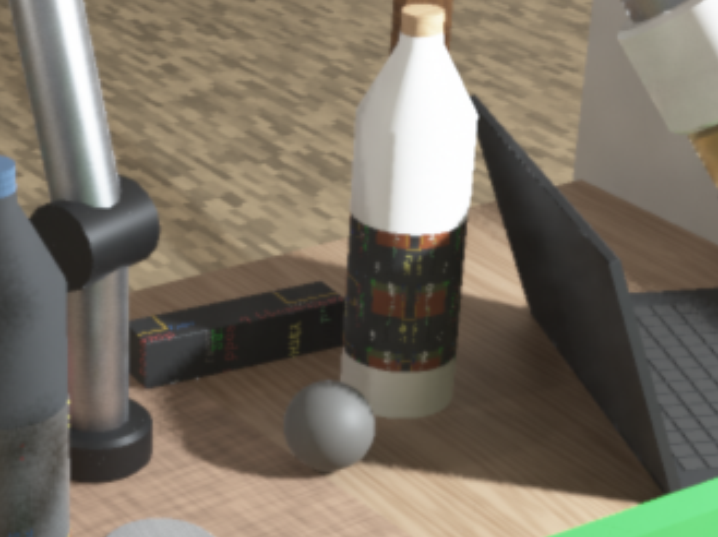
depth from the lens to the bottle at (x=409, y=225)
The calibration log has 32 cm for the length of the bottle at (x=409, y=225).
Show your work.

True size = 32.0 cm, as given
Edges: (391, 415), (425, 4)
Size in pixels = √((425 − 391)² + (415 − 4)²) = 412 px
Focal length ≈ 1990 px
Depth = focal length × true size ÷ size in pixels = 1990 × 32.0 ÷ 412 = 154.6 cm
